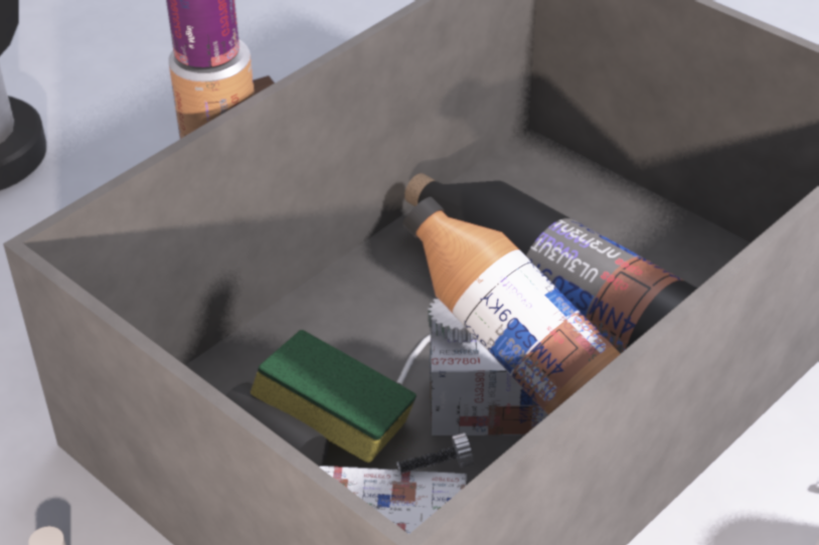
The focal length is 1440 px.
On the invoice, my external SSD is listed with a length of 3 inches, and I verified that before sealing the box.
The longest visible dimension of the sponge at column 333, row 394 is 4.6 inches.
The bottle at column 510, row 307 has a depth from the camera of 40.3 inches.
